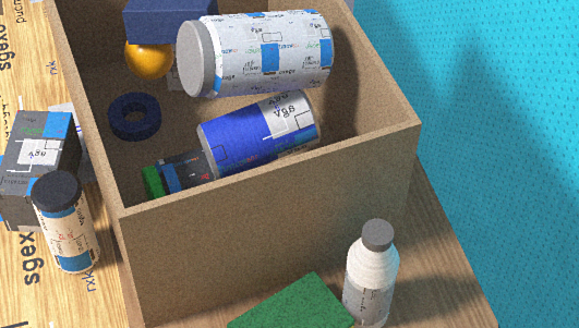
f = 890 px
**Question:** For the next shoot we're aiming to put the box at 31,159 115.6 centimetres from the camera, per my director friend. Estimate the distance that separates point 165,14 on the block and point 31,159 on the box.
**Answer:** Around 22.4 centimetres.

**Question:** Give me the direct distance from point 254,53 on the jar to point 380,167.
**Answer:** Around 16.8 centimetres.

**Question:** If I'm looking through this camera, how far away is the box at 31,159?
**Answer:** Around 100.1 centimetres.

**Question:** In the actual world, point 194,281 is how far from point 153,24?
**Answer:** Around 30 centimetres.

